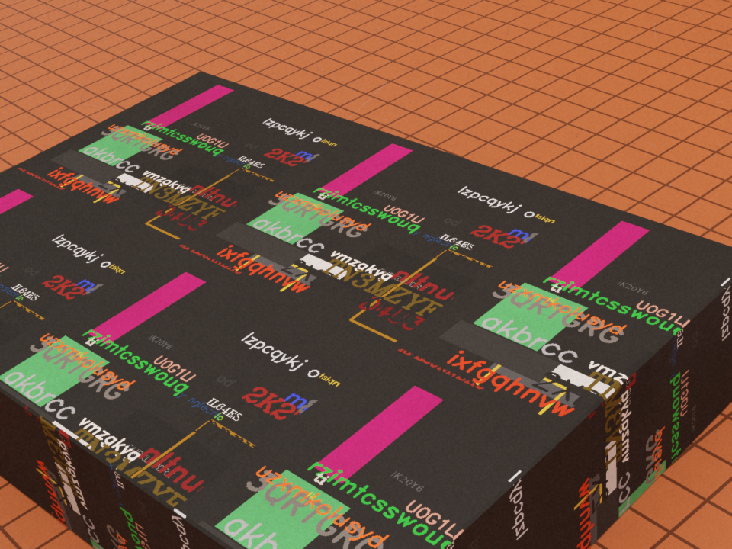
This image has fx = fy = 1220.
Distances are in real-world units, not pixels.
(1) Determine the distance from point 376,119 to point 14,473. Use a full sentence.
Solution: As the crow flies, point 376,119 to point 14,473 is 27.9 centimetres.
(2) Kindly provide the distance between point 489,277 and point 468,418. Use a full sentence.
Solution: Point 489,277 and point 468,418 are 6.9 centimetres apart.
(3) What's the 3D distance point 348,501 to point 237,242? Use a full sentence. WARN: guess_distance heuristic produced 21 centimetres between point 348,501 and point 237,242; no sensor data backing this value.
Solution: Between point 348,501 and point 237,242, the distance is 14 centimetres.
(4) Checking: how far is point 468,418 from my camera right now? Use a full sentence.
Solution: Measured from the camera, point 468,418 is 34.1 centimetres away.
